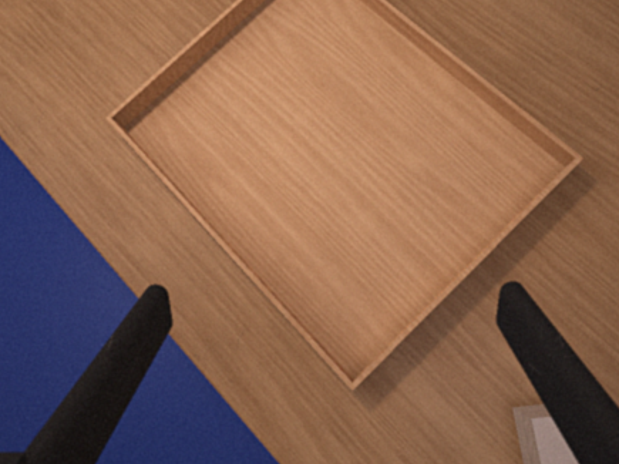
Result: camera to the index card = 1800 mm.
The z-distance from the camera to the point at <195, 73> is 424 mm.
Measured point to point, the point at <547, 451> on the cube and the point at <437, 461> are 78 mm apart.
